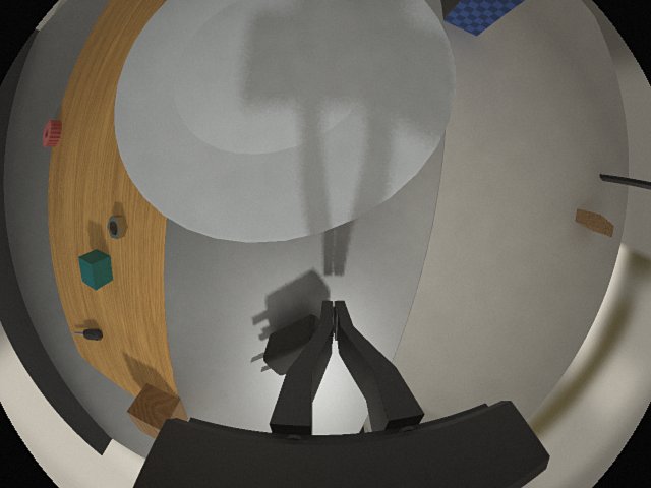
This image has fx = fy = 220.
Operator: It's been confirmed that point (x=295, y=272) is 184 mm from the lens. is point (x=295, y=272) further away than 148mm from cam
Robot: yes
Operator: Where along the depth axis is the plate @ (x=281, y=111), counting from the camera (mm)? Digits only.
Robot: 144
